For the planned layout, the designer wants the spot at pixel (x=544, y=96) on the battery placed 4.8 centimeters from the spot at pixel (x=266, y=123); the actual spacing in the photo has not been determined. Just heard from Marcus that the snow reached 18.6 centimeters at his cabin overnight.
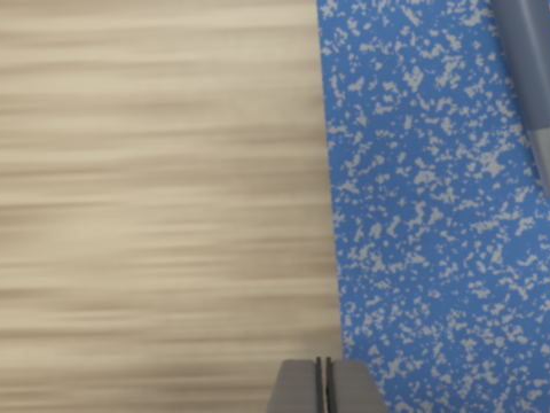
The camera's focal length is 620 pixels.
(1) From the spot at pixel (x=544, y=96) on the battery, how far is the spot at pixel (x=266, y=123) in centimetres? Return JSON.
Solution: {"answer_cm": 5.8}
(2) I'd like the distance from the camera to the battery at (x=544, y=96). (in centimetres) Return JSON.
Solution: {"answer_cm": 12.4}
